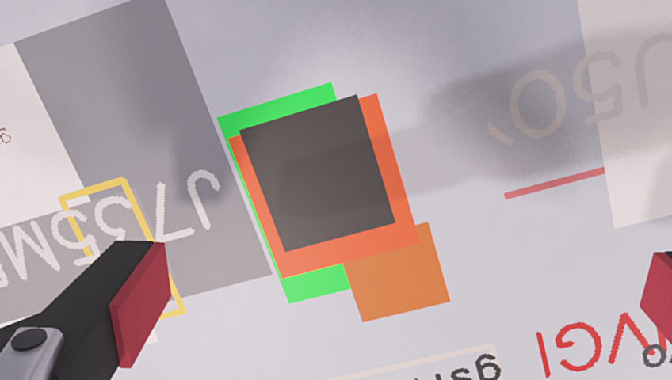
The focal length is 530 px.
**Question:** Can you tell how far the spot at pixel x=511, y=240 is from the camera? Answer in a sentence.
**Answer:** It's 12.9 centimeters away.

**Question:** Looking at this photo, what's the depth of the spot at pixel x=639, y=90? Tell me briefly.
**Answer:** About 11.6 centimeters.

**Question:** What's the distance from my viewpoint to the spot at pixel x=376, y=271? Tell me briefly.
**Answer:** Close to 13.4 centimeters.

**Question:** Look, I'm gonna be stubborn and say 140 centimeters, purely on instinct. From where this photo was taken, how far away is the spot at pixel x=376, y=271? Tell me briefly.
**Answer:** Approximately 13.4 centimeters.

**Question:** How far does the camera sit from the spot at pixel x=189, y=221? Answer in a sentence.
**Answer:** The depth is 13.3 centimeters.

